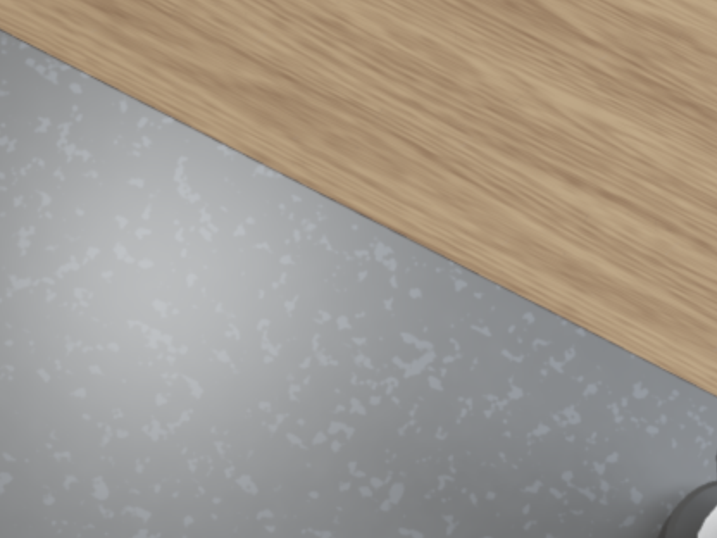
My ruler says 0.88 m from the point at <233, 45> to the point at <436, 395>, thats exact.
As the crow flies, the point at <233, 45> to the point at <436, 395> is 0.88 m.
